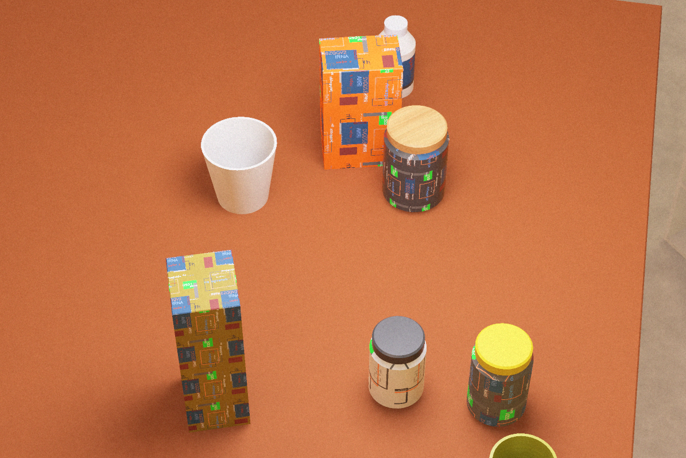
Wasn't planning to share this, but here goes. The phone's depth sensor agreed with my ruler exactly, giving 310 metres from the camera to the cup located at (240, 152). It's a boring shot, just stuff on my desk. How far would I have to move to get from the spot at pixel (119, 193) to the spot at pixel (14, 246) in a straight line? 0.15 metres
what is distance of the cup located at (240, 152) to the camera I think there's been a mix-up: it looks like 1.74 metres, not 310 metres.
